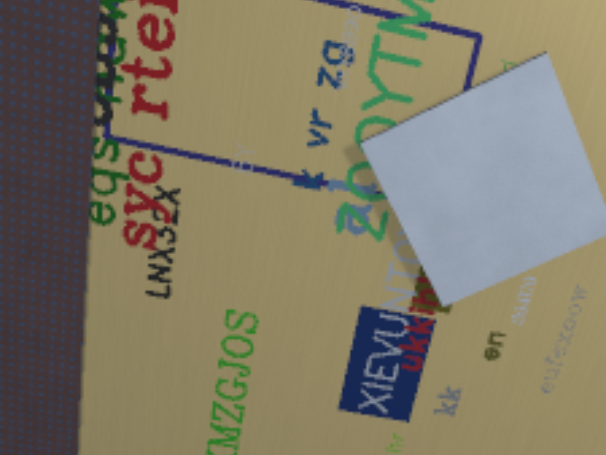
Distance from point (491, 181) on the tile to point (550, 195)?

29 millimeters

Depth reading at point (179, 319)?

384 millimeters

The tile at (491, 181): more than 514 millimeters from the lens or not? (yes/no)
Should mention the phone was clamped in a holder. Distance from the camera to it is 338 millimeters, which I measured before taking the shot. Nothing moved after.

No

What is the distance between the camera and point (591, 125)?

329 millimeters

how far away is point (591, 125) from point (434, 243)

89 millimeters

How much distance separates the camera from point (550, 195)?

337 millimeters

